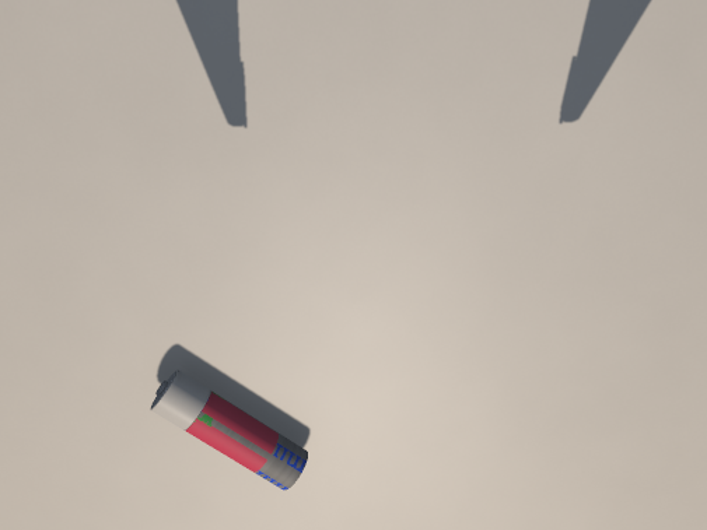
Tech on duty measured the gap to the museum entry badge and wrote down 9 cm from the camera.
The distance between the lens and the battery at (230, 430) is 21 cm.
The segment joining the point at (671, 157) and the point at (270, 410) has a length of 14 cm.
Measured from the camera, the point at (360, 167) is 19 cm away.
